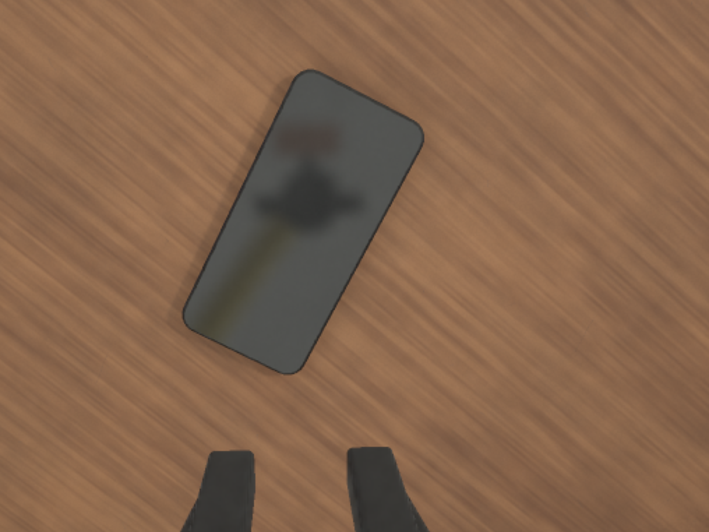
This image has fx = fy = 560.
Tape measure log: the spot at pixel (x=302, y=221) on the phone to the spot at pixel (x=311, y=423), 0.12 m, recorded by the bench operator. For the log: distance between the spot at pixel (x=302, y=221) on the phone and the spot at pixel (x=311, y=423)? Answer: You said it's 0.12 m.
